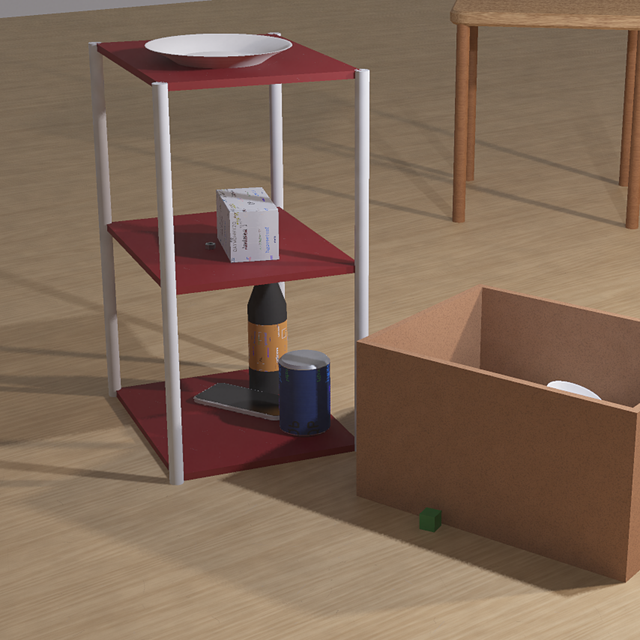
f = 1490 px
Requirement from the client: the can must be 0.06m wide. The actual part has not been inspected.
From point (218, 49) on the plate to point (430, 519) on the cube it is 0.71m.
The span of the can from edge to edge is 0.07m.
